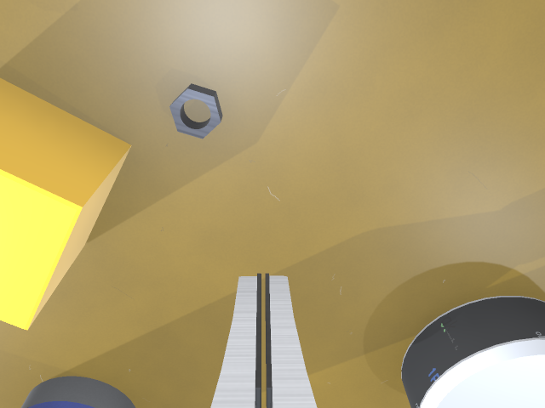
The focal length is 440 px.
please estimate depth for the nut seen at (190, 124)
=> 15.8 cm
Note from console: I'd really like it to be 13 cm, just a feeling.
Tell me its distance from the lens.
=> 15.8 cm
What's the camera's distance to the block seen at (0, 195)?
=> 11.7 cm
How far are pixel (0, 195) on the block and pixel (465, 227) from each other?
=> 17 cm
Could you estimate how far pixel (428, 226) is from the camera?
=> 18.5 cm
